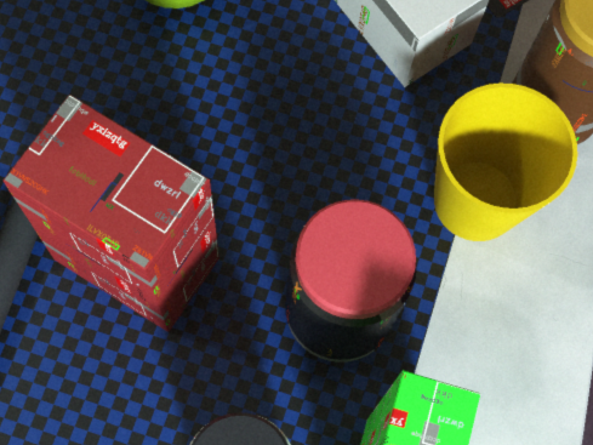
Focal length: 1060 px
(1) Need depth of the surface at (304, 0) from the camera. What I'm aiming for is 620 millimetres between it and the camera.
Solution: 812 millimetres.
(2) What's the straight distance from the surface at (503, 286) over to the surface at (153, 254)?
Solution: 283 millimetres.
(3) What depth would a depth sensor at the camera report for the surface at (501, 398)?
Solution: 722 millimetres.
